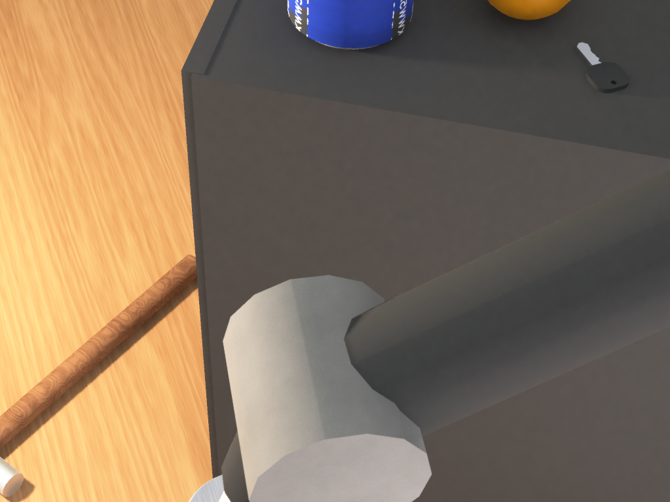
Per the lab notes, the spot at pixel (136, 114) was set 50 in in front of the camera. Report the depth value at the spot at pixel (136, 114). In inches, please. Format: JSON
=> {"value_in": 50}
